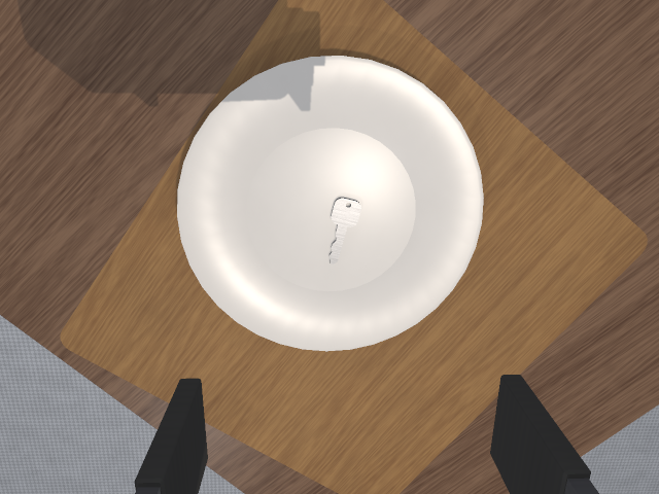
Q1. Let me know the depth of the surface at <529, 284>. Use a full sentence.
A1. The surface at <529, 284> has a depth from the camera of 413 millimetres.

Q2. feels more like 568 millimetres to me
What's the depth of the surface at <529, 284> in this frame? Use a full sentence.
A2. The distance from the camera to the surface at <529, 284> is 413 millimetres.

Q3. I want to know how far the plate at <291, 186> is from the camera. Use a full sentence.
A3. Seen from the camera, the plate at <291, 186> lies at a depth of 367 millimetres.

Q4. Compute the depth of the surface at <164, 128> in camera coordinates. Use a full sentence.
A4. Measured from the camera, the surface at <164, 128> is 351 millimetres away.

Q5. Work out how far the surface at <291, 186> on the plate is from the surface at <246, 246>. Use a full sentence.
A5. The 3D distance between the surface at <291, 186> on the plate and the surface at <246, 246> comes to 60 millimetres.

